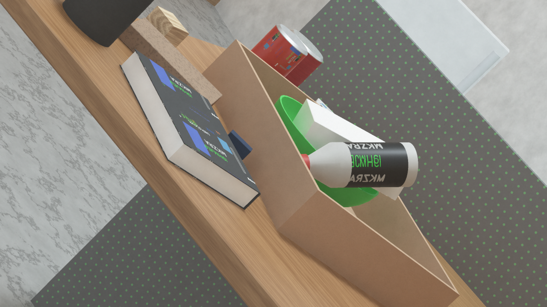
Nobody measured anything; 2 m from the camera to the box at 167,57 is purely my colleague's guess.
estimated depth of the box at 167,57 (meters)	2.1
